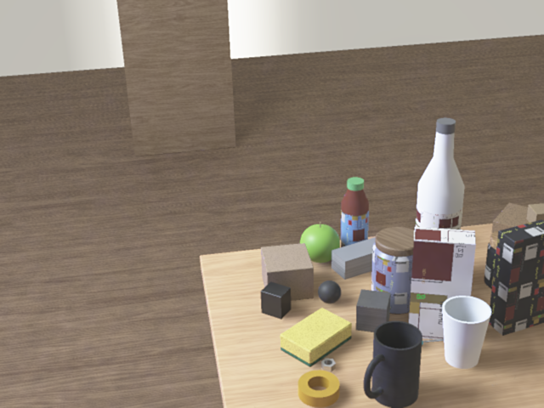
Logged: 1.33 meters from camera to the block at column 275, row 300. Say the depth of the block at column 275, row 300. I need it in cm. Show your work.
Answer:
Depth = 133.0 cm (given)
So the depth is 133.0 cm.
